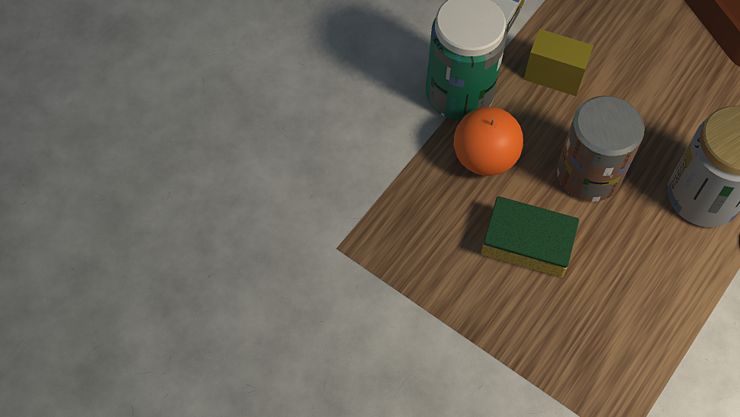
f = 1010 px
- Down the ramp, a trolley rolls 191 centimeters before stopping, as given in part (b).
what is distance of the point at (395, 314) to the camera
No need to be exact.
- 107 centimeters.
